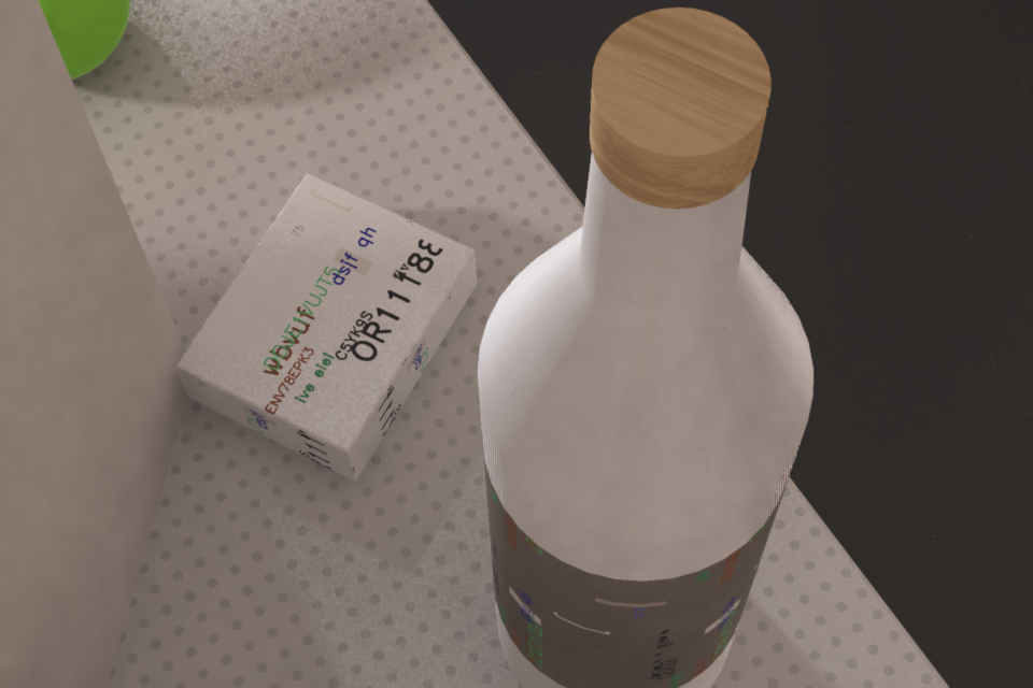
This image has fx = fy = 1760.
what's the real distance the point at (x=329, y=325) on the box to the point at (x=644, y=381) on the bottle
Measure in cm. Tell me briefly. Somewhere around 24.6 centimetres.
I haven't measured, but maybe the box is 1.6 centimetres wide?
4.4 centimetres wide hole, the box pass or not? No.
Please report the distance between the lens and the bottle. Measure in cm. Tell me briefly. 35.4 centimetres or so.
